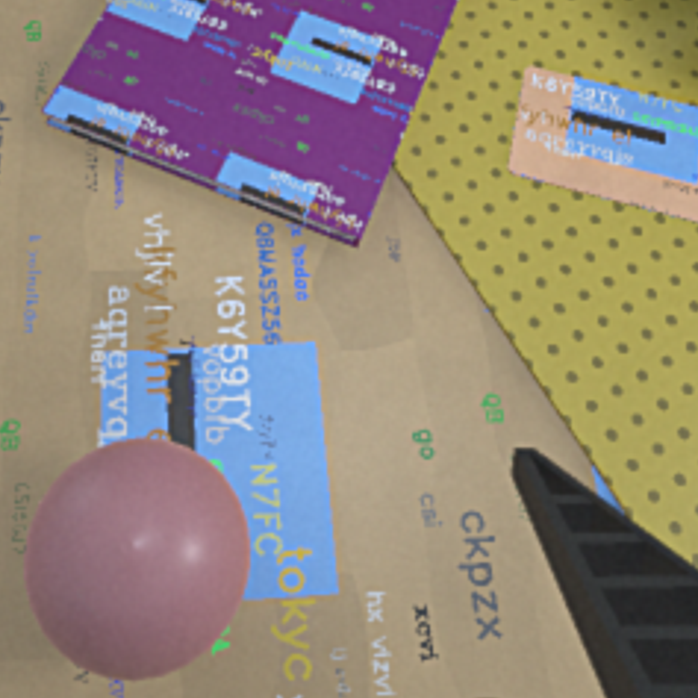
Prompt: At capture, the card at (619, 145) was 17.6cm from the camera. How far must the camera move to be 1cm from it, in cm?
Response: That would be 16.6cm.

